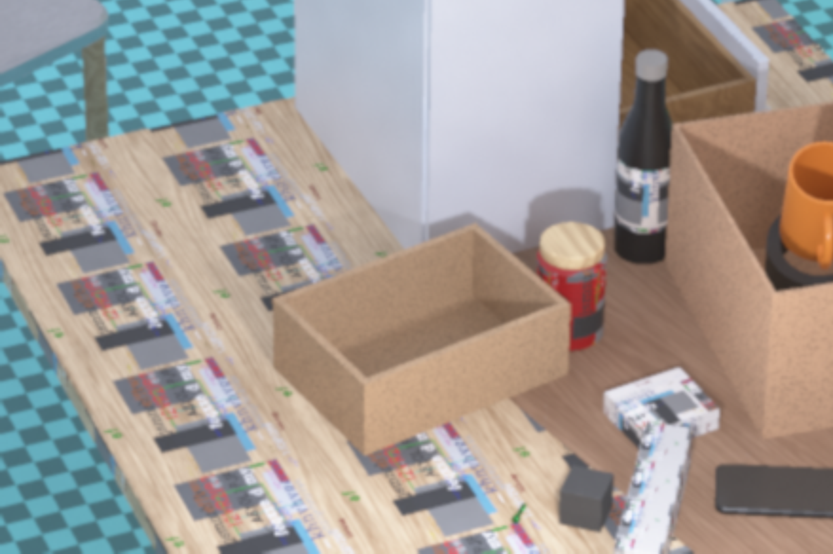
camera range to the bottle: 391 cm.
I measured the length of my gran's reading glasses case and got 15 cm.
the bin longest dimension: 27 cm.
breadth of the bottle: 5 cm.
